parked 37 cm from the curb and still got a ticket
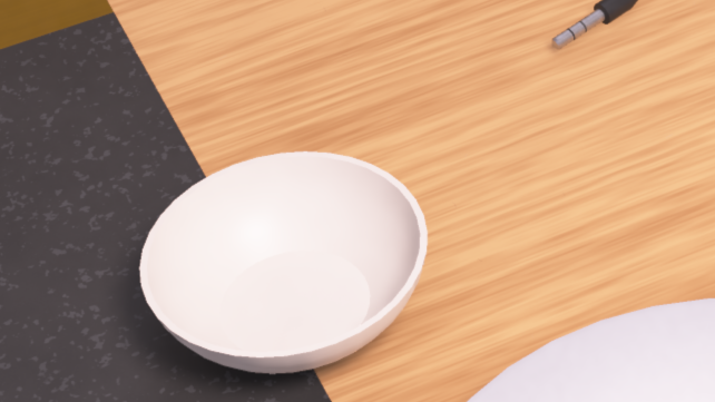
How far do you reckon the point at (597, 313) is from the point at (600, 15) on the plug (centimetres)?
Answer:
~18.7 centimeters
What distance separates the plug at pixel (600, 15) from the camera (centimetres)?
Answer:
~125.1 centimeters
